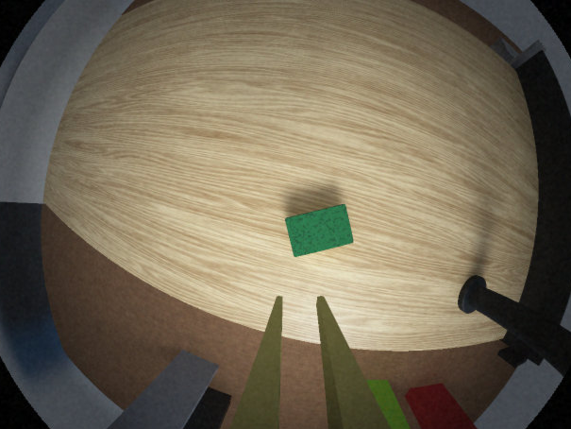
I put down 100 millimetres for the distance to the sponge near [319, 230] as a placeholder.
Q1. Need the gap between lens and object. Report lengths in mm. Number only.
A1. 289

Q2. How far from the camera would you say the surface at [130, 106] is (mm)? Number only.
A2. 367

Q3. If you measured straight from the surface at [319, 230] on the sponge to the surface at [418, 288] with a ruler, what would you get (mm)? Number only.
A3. 242

